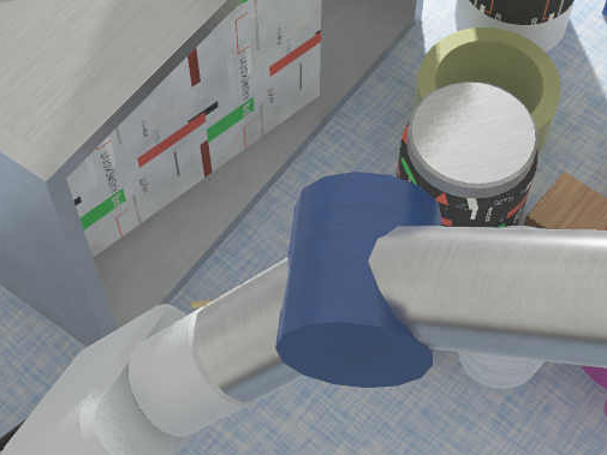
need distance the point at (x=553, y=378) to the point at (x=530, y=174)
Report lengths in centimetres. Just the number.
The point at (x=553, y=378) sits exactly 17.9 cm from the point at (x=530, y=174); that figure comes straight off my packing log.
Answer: 17.9
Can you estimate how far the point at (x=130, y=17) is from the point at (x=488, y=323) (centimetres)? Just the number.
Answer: 36.1
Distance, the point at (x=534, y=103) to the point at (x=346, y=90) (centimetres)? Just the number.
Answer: 16.6
